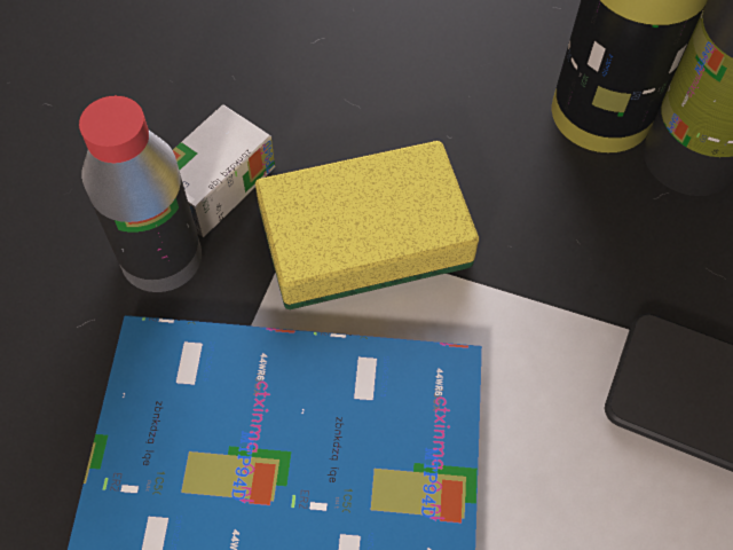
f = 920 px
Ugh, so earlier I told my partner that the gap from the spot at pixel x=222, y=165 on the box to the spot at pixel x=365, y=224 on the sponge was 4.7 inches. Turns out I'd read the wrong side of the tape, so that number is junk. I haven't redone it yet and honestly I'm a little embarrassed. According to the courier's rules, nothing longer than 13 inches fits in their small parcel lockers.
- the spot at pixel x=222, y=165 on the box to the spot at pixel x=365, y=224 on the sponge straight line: 3.6 inches
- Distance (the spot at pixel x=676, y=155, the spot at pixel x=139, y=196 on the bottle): 12.3 inches
